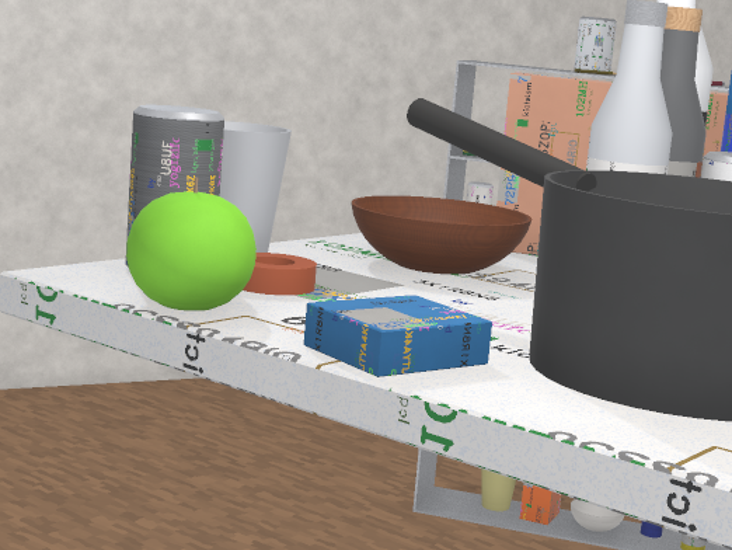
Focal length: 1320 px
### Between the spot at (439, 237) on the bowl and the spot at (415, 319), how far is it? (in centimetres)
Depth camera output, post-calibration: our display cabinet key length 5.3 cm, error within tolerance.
Measured in 3D, the distance from the spot at (439, 237) on the bowl to the spot at (415, 319) is 26.4 cm.

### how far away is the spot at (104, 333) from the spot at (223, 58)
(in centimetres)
The Euclidean distance from the spot at (223, 58) to the spot at (104, 333) measures 271.4 cm.

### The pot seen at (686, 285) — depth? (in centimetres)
Measured from the camera, the pot seen at (686, 285) is 71.3 cm away.

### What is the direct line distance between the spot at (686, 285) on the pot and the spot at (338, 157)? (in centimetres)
The Euclidean distance from the spot at (686, 285) on the pot to the spot at (338, 157) measures 305.8 cm.

